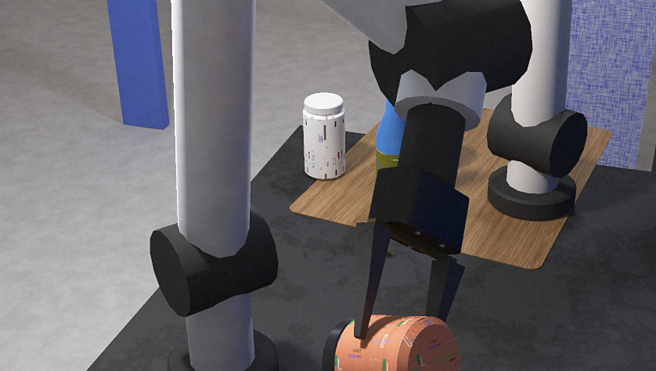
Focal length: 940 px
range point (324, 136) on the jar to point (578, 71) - 53.6 inches
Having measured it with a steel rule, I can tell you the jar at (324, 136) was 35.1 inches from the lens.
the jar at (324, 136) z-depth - 35.1 inches
